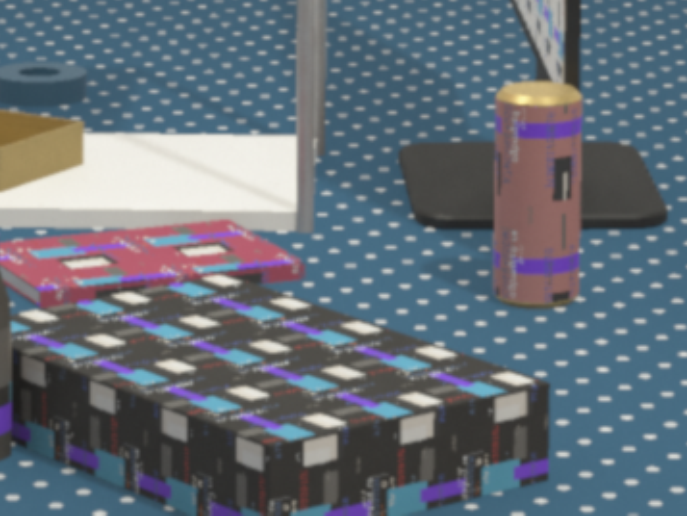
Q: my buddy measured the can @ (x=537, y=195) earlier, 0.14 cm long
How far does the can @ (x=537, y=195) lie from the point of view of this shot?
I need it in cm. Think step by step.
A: 0.14 cm can't be right, so I'll go by the picture.
True size ≈ 14.0 cm
Endpoints: (535, 309), (539, 81)
Size in pixels = √((539 − 535)² + (309 − 81)²) = 228 px
Focal length ≈ 4410 px
Depth = focal length × true size / size in pixels = 4410 × 14.0 / 228 = 270.8 cm
